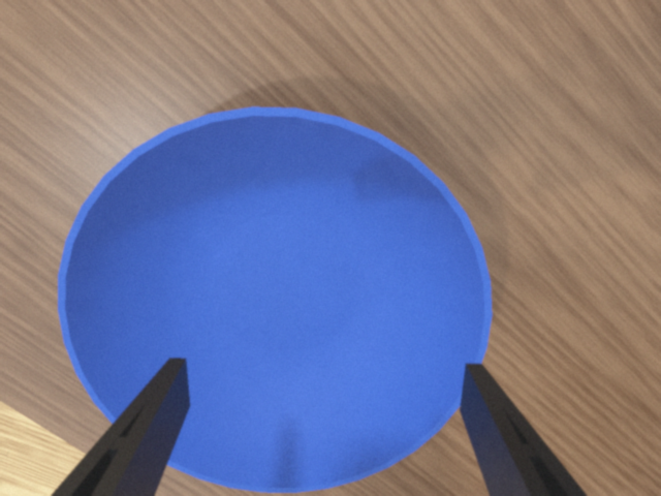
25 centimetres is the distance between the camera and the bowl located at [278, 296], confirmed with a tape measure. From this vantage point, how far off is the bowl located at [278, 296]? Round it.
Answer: 25 centimetres
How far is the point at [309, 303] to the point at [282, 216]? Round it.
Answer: 5 centimetres
